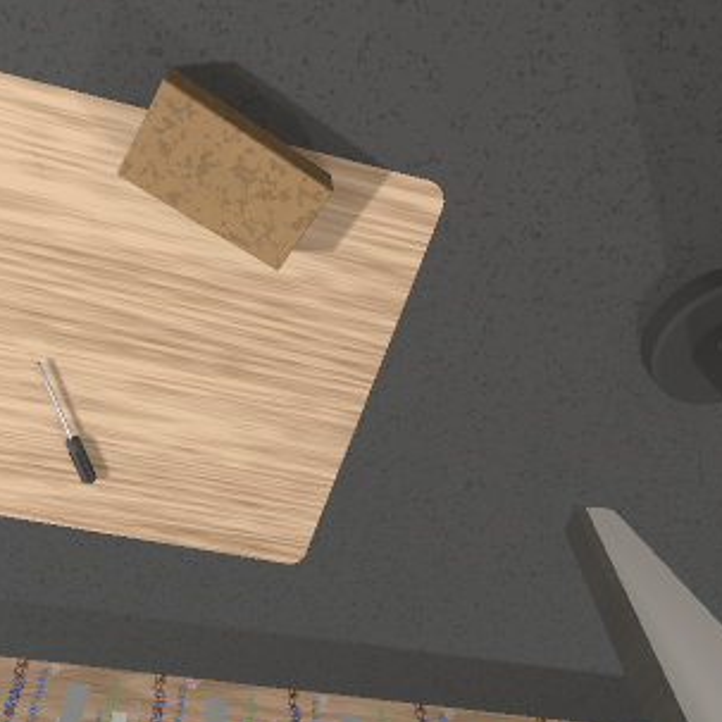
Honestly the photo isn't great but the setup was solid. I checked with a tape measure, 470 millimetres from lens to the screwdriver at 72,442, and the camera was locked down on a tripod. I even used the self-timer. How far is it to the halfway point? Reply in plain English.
Going by the figure you gave, it's 235 millimetres.
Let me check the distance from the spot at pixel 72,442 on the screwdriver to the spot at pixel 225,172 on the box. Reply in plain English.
Straight-line distance, the spot at pixel 72,442 on the screwdriver to the spot at pixel 225,172 on the box: 231 millimetres.
